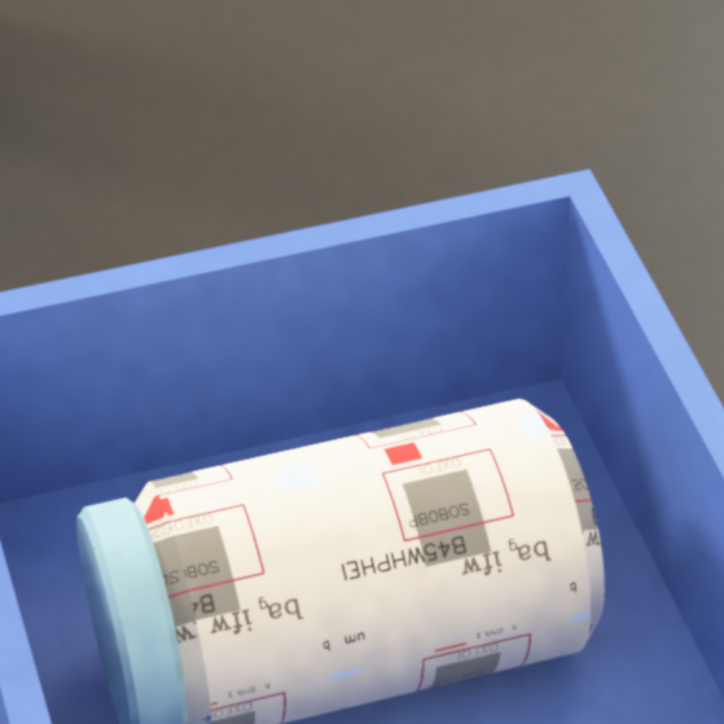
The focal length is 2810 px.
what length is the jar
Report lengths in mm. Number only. 133
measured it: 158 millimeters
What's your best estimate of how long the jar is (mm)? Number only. 158
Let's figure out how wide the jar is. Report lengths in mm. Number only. 80
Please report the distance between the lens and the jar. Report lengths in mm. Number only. 841
